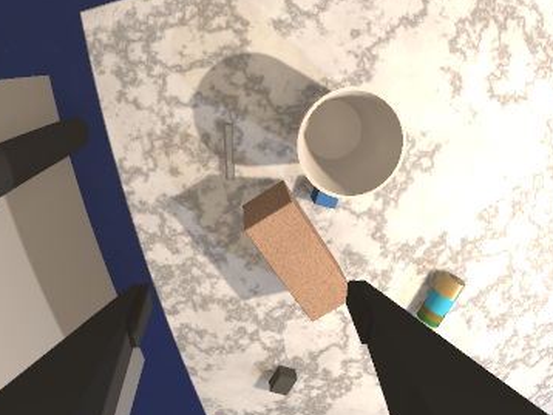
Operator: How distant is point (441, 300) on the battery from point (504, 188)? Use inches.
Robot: Estimated: 5.9 inches.
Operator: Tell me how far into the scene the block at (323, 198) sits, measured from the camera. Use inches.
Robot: I'd estimate 14.8 inches.
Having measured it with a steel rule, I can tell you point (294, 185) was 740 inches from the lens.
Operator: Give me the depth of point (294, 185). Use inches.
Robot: 740 inches can't be right. It looks like about 15.5 inches.
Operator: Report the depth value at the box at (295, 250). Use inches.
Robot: 13.6 inches or so.
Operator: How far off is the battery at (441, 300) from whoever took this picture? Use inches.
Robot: Depth: 16.9 inches.
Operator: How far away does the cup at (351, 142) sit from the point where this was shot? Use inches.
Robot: About 14.9 inches from the camera.
